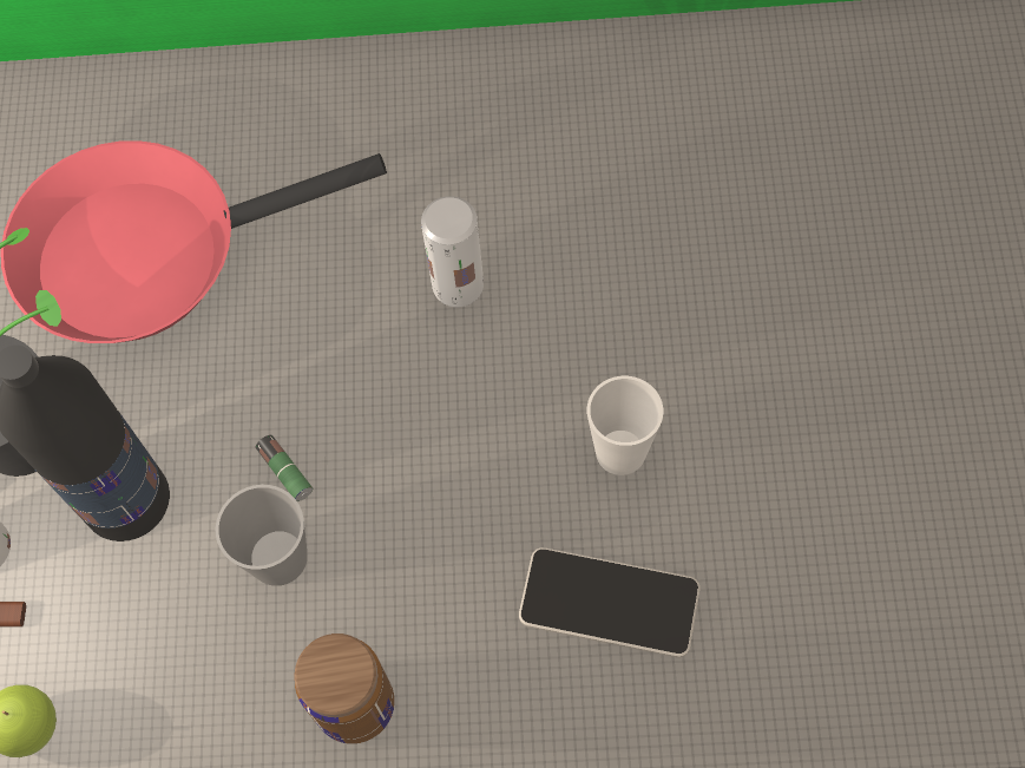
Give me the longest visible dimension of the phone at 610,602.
roughly 158 millimetres
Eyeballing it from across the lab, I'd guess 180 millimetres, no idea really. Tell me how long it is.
roughly 158 millimetres
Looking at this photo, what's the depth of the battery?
roughly 1377 millimetres
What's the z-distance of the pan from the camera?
roughly 1511 millimetres
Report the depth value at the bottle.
roughly 1178 millimetres
